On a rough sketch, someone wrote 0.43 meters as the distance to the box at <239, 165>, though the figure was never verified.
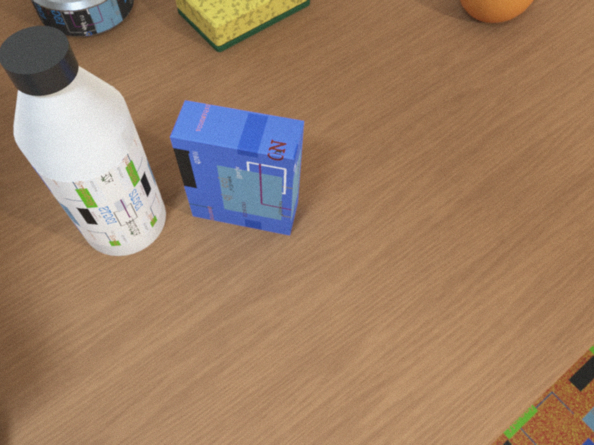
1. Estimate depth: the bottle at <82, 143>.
~0.238 meters.
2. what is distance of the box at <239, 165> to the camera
~0.282 meters.
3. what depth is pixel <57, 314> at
~0.311 meters.
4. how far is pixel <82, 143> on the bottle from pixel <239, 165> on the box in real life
~0.084 meters.
